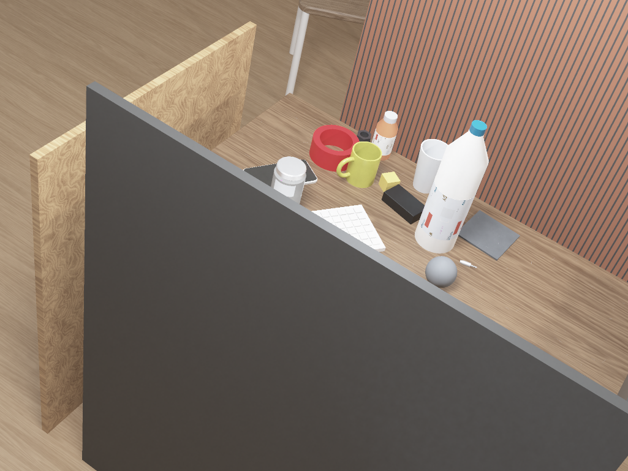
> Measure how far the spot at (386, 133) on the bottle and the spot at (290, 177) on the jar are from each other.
Just about 0.32 metres.
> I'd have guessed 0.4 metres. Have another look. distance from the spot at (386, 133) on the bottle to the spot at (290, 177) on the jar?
About 0.32 metres, straight-line.
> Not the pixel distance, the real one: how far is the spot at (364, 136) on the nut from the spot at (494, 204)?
Straight line: 0.54 metres.
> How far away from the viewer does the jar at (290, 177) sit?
About 1.82 metres.
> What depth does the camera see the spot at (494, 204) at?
The spot at (494, 204) sits about 2.5 metres away.
